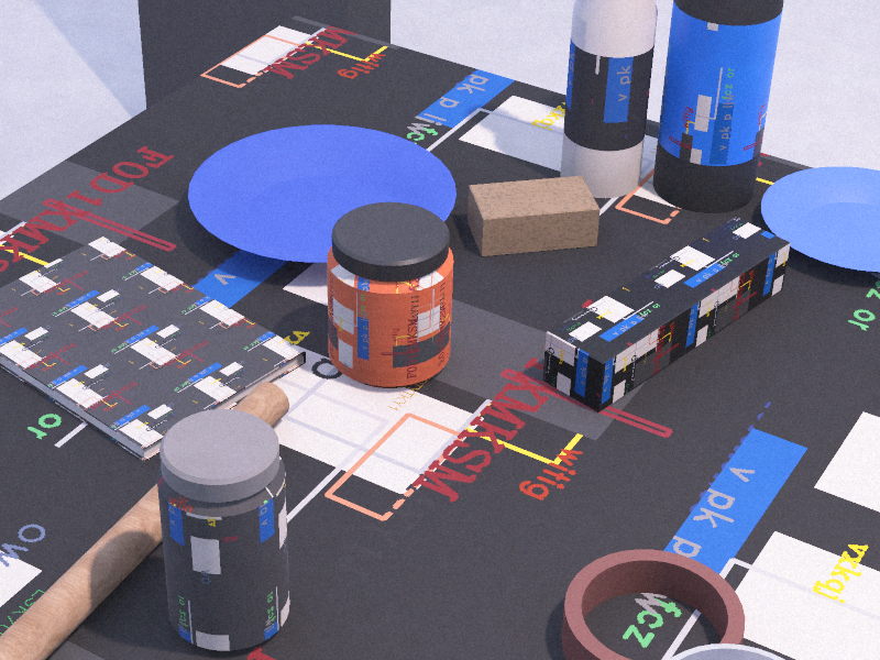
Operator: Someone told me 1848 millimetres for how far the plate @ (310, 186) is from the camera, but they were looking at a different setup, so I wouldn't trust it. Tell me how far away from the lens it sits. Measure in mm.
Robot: 1271
